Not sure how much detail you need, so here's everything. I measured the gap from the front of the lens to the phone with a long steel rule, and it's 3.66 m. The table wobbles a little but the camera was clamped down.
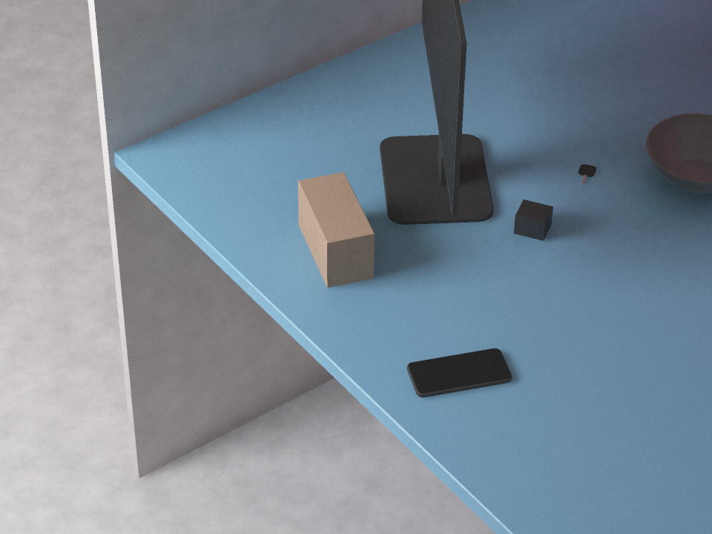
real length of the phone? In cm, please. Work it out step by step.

Distance ≈ 366.0 cm (your figure)
Edge pixels: (411, 380), (507, 364)
Apparent size = √((507 − 411)² + (380 − 364)²) = 97 px
Focal length ≈ 2000 px
Real size = distance × apparent size ÷ focal length = 366.0 × 97 ÷ 2000 = 17.8 cm
